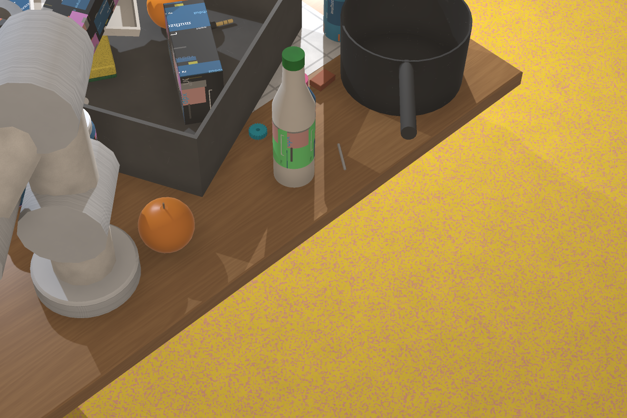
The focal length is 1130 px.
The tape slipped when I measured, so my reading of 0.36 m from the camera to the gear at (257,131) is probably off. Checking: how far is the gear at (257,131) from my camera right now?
1.7 m
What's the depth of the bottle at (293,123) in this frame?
1.54 m
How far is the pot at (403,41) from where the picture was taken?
1.84 m
